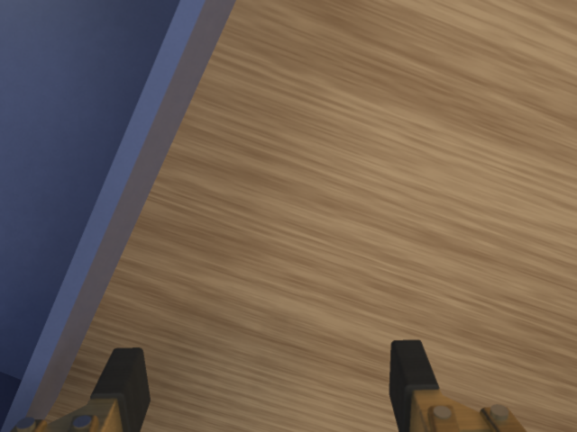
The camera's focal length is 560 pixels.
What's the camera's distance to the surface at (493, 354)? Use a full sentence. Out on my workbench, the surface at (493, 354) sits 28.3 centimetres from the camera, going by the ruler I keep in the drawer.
The surface at (493, 354) is at a depth of 28.3 centimetres.
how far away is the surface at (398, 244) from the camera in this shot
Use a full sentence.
The range from the camera to the surface at (398, 244) is 26.2 centimetres.
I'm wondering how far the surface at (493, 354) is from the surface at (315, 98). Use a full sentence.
The 3D distance between the surface at (315, 98) and the surface at (493, 354) comes to 15.7 centimetres.
